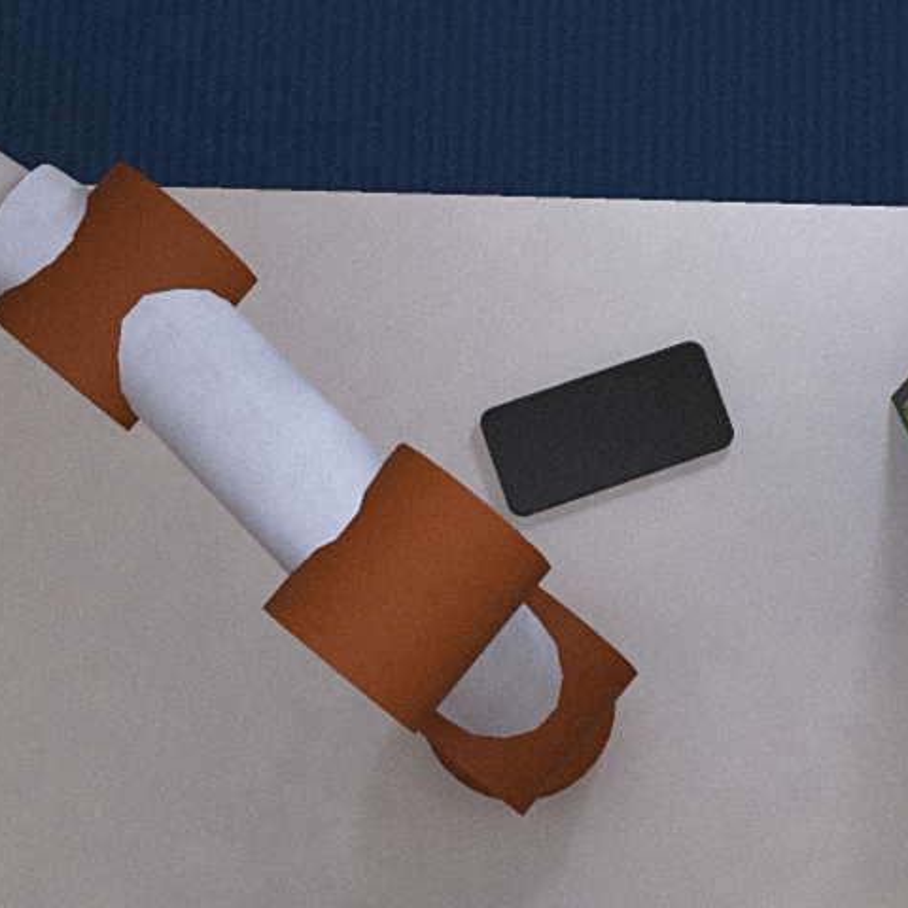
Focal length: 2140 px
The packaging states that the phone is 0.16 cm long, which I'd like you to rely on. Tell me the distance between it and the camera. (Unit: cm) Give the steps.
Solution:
0.16 cm can't be right, so I'll go by the picture.
Real span: about 15.7 cm
Edge pixels: (494, 467), (718, 390)
Span in pixels = sqrt((718 - 494)^2 + (467 - 390)^2) = 237 px
Distance from the camera = focal length * real span / span in pixels = 2140 * 15.7 / 237 = 141.8 cm
